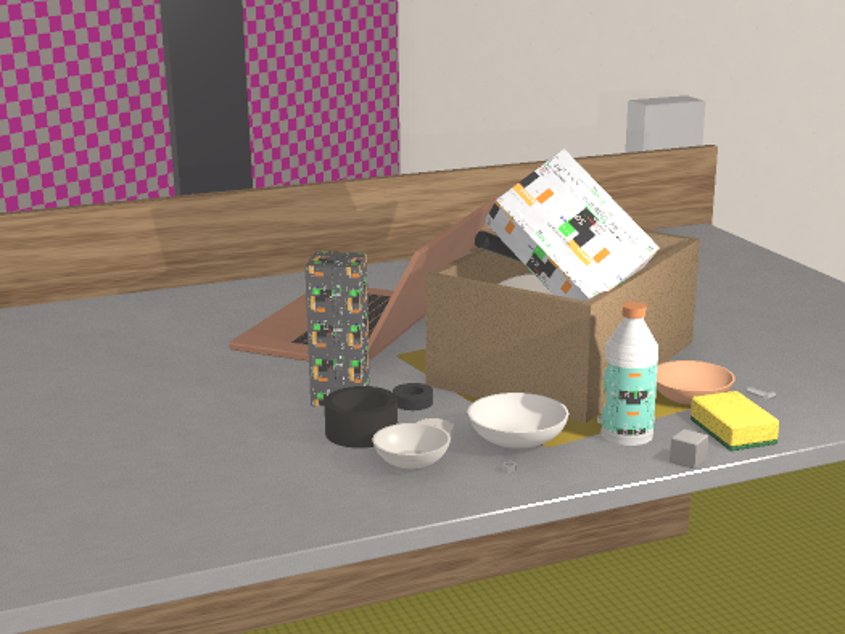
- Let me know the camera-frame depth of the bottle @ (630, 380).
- About 1.71 meters.
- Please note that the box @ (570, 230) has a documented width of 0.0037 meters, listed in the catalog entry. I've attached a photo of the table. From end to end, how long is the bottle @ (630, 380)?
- About 0.19 meters.
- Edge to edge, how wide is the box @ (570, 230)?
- It looks closer to 0.19 meters, so I'd double-check that 0.0037 meters.
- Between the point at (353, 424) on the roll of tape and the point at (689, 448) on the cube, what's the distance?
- About 0.43 meters.
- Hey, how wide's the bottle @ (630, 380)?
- About 0.07 meters.
